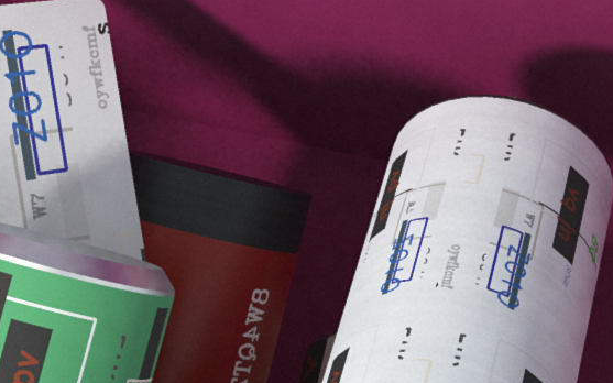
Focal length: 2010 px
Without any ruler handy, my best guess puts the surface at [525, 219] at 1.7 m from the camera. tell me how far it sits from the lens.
The distance between the lens and the surface at [525, 219] is 0.433 m.

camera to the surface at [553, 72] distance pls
The z-distance from the camera to the surface at [553, 72] is 0.505 m.

